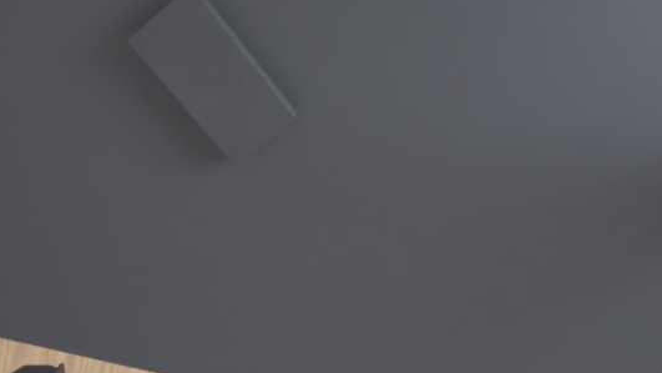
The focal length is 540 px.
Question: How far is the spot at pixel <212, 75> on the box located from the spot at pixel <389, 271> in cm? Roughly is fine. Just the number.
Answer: 18

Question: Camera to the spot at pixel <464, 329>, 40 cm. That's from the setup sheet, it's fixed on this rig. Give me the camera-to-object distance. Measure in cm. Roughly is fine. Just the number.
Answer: 40

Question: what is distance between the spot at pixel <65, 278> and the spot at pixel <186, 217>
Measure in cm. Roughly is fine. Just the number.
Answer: 10

